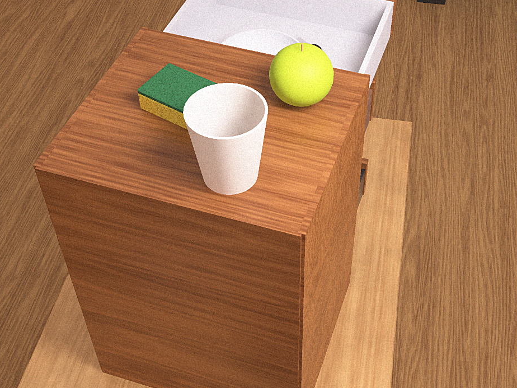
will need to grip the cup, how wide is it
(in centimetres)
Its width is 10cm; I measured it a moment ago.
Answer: 10 centimetres wide.
